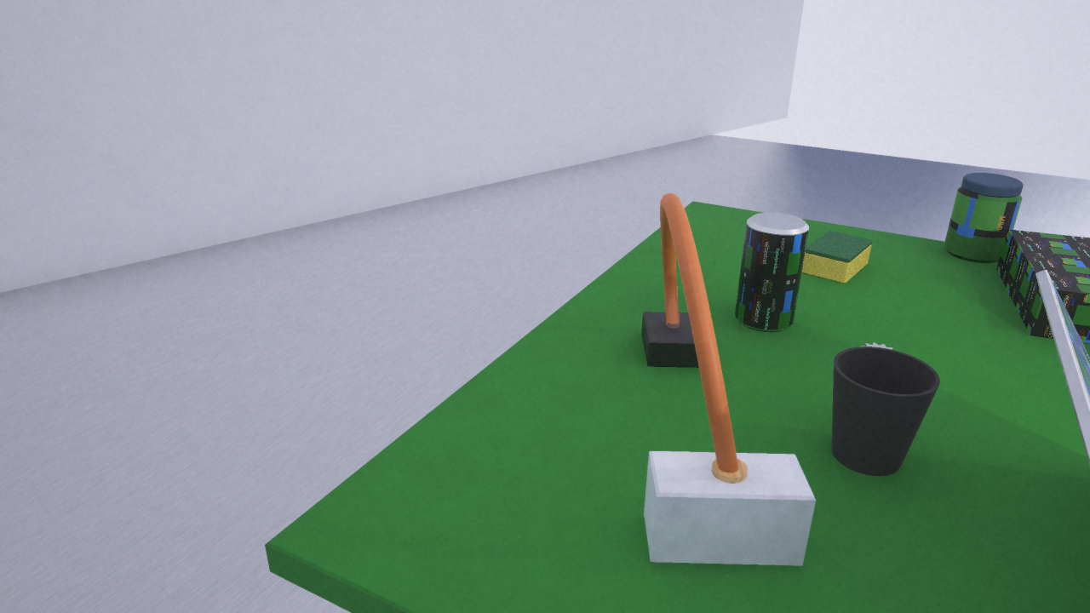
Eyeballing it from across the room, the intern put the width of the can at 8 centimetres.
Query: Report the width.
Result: 6.4 centimetres
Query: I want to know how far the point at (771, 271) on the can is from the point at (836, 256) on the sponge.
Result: 20.2 centimetres
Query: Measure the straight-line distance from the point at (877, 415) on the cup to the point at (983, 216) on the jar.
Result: 58 centimetres
